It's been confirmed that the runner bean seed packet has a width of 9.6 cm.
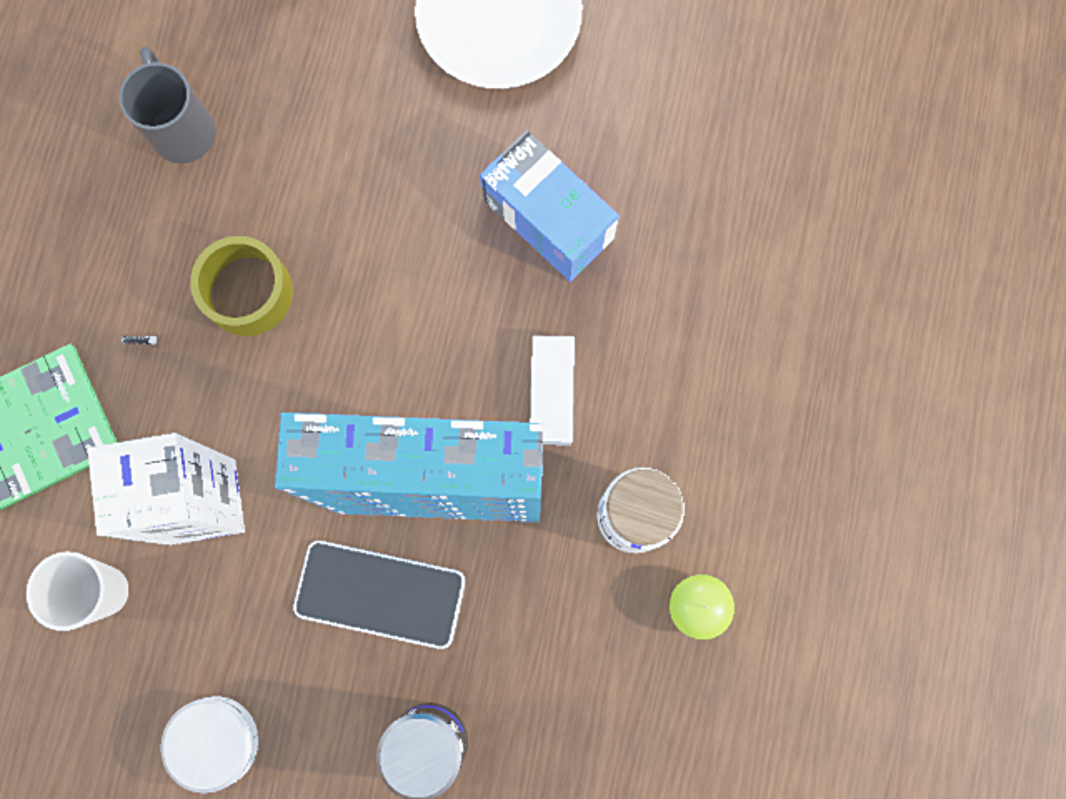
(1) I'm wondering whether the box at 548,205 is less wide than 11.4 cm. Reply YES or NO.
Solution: YES.
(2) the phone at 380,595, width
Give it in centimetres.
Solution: 7.4 cm or so.
